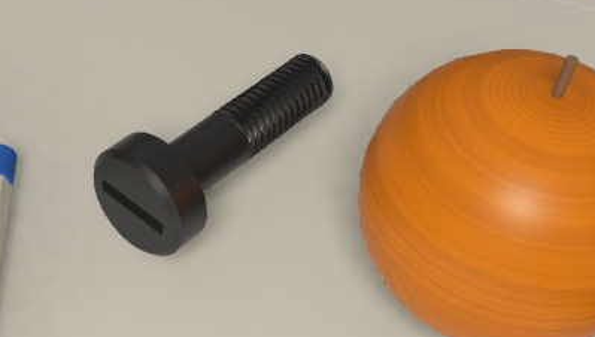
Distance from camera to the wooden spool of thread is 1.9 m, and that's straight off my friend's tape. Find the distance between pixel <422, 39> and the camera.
approx. 0.361 m
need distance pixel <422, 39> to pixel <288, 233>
approx. 0.098 m
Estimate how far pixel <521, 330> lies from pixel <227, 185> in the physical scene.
approx. 0.093 m
